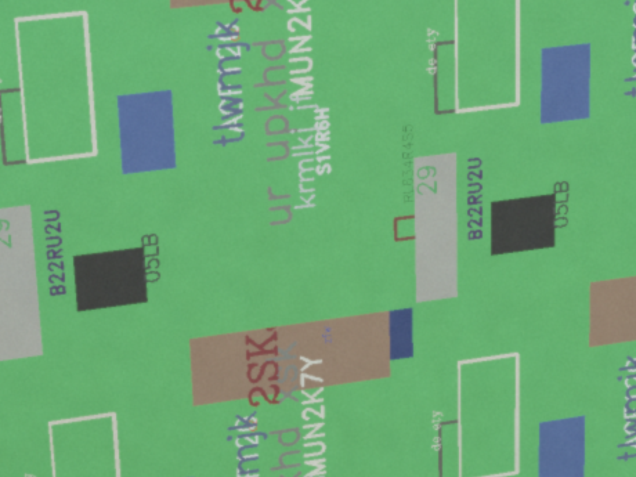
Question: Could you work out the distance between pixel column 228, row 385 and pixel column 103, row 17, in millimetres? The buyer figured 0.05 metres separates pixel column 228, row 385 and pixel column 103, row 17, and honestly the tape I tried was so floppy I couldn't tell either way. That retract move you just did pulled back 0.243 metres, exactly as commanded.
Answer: 61

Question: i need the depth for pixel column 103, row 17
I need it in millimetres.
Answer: 340

